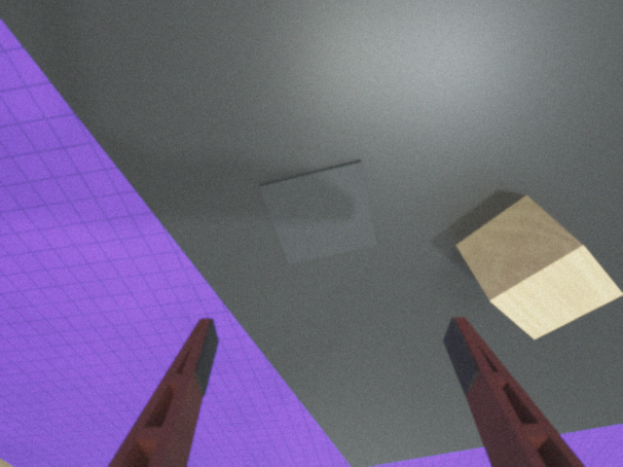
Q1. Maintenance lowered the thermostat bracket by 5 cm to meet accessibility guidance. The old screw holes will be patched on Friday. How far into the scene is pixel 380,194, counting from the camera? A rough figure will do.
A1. Around 18 cm.

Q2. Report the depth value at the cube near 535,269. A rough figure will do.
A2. Around 16 cm.

